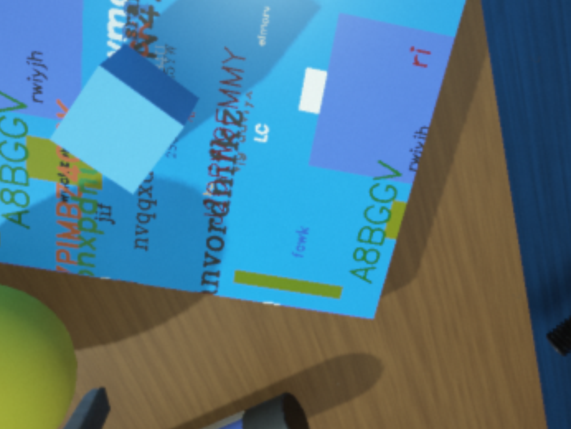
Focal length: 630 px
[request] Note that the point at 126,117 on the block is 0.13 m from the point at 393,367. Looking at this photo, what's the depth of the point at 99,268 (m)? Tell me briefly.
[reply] That's 0.197 metres.
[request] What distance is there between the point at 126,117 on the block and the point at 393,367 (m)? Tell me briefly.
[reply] Straight line: 0.13 metres.
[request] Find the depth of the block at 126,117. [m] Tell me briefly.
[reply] 0.151 metres.
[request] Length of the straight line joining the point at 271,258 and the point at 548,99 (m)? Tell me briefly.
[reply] I get 0.094 metres.
